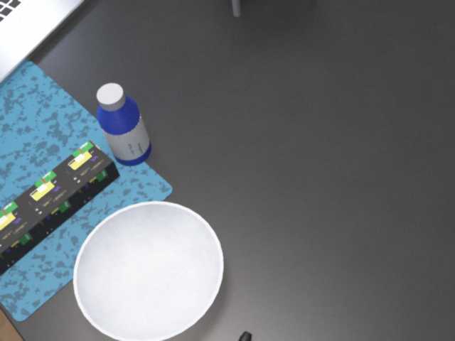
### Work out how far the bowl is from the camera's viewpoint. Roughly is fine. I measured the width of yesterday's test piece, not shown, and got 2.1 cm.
72 cm

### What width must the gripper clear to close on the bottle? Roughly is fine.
5 cm

